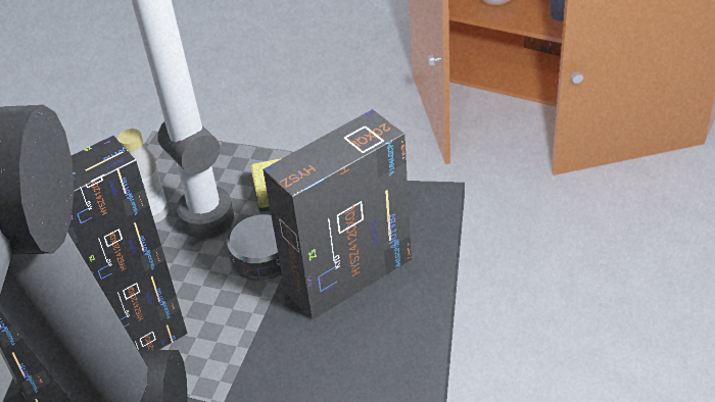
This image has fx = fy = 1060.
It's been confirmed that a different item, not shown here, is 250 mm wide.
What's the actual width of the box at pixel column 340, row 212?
The box at pixel column 340, row 212 measures 173 mm across.
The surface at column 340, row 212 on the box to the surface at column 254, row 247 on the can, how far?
Between the surface at column 340, row 212 on the box and the surface at column 254, row 247 on the can, the distance is 172 mm.
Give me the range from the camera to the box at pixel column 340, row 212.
The camera is separated from the box at pixel column 340, row 212 by 1198 mm.
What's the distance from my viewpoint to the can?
The distance between the lens and the can is 1333 mm.
